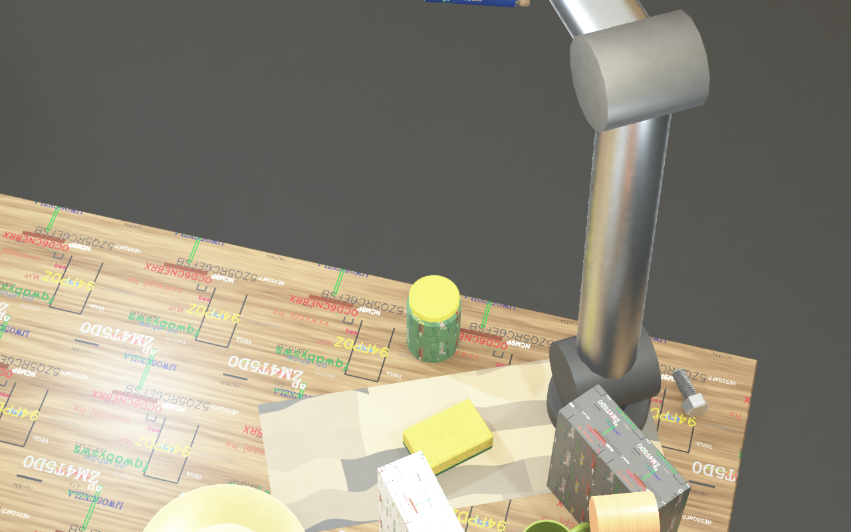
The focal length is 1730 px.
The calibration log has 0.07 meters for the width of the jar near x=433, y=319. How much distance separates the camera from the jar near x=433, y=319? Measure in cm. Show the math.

True span ≈ 7.0 cm (as stated)
Endpoints: (407, 318), (460, 319)
Span in the image = sqrt((460 - 407)^2 + (319 - 318)^2) = 53 px
Depth = focal length * true span / span in the image = 1730 * 7.0 / 53 = 228.5 cm
